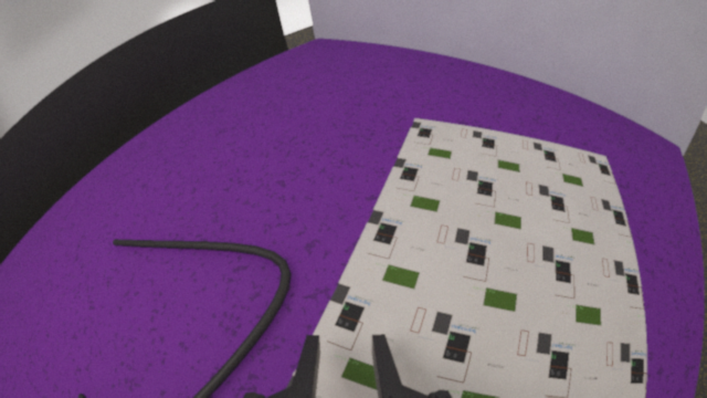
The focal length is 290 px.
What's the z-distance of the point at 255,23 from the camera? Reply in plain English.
The depth is 0.6 m.

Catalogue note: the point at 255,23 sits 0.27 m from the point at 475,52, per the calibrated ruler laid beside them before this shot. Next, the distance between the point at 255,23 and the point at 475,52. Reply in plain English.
The stated value is 0.27 m.

